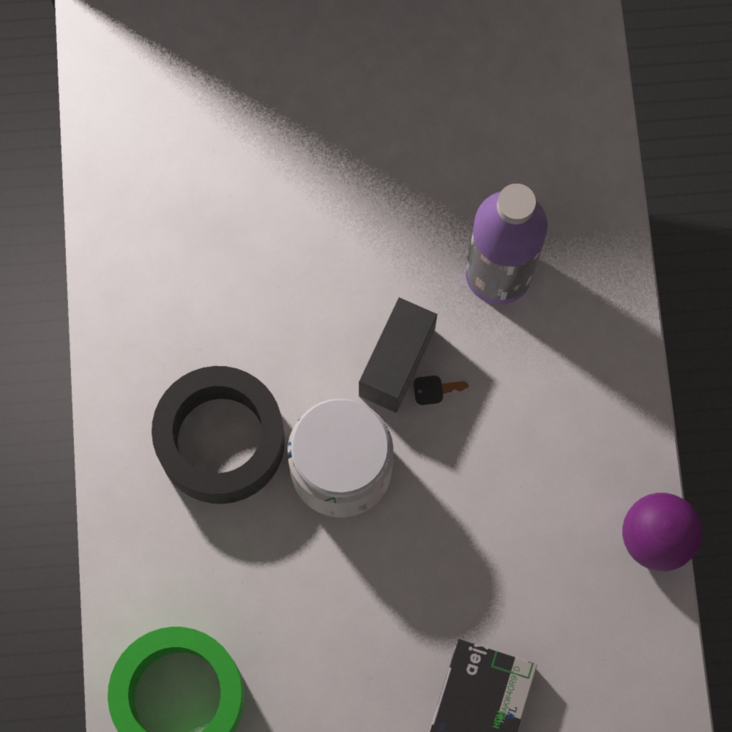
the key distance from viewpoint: 5.3 ft
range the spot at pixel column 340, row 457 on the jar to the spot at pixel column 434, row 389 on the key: 0.5 ft
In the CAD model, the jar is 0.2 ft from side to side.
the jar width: 0.2 ft
